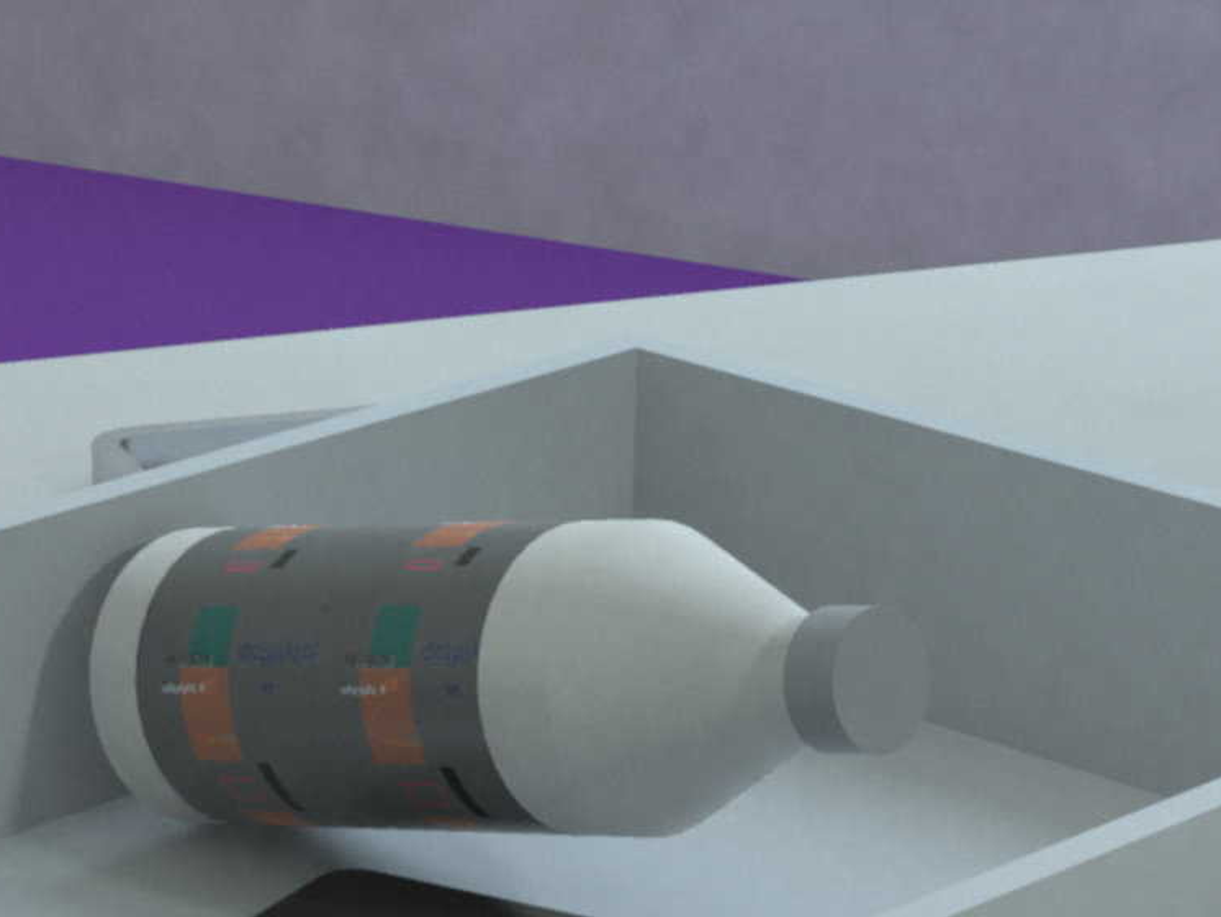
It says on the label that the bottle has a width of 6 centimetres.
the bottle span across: 6 centimetres
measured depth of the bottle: 110 centimetres
